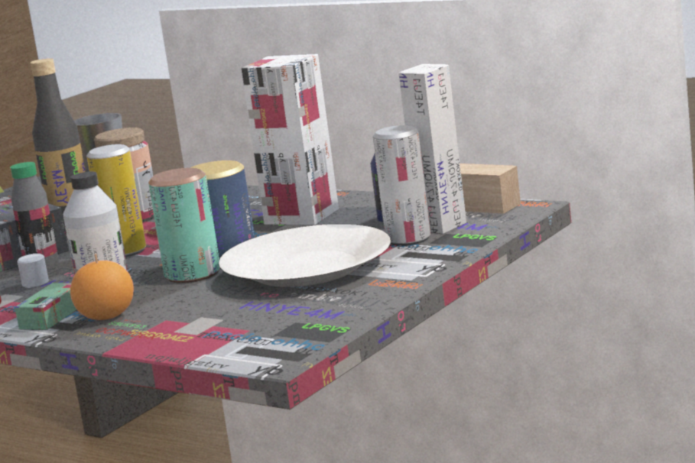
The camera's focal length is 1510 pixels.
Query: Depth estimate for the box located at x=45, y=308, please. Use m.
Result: 1.63 m.
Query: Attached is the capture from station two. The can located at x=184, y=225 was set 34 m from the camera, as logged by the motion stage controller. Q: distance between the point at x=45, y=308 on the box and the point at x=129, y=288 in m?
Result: 0.09 m.
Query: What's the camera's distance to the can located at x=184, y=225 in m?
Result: 34 m can't be right. It looks like about 1.71 m.
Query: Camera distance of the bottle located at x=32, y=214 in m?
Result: 1.85 m.
